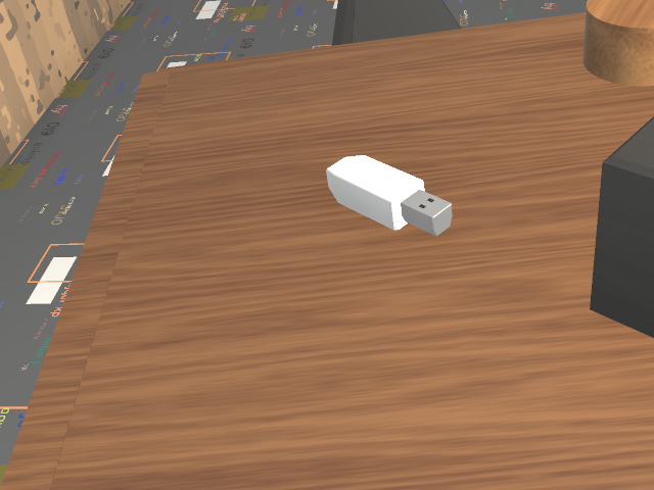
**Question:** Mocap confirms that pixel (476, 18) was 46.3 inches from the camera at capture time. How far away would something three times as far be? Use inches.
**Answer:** 138.9 inches.

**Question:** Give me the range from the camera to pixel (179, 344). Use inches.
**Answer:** About 10.1 inches.

